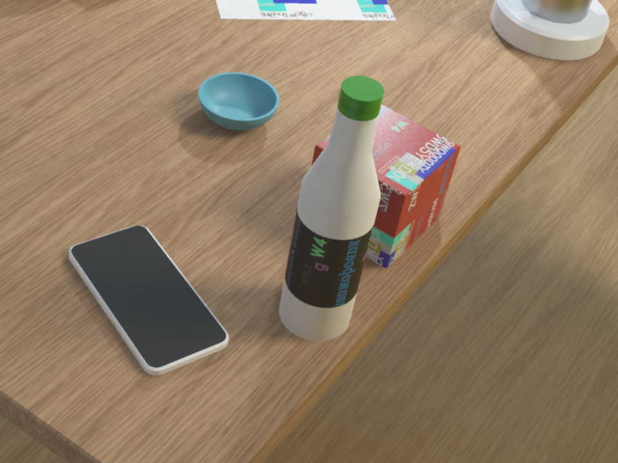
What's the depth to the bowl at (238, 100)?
1.067 m
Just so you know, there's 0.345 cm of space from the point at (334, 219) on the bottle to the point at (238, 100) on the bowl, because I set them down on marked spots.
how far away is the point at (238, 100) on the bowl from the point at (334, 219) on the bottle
I think there's been a mix-up: it looks like 0.345 m, not 0.345 cm.
